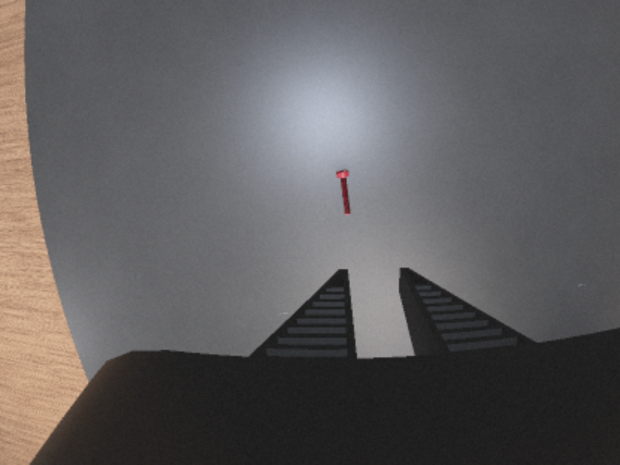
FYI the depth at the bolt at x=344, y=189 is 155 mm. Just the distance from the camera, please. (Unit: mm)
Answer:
155 mm
